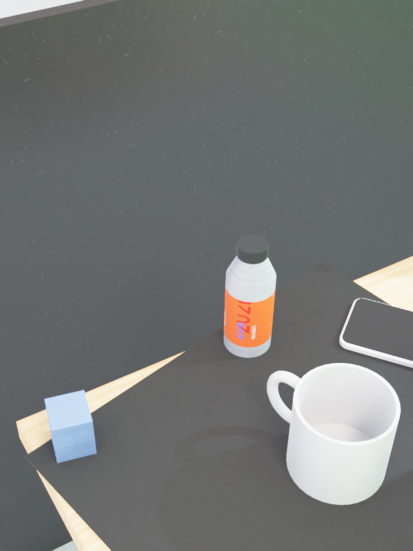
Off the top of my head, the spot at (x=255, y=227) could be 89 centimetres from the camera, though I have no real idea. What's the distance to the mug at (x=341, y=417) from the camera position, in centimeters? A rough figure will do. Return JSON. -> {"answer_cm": 77}
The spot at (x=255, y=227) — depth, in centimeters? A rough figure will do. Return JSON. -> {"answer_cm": 127}
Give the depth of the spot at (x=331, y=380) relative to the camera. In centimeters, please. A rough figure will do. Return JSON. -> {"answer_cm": 74}
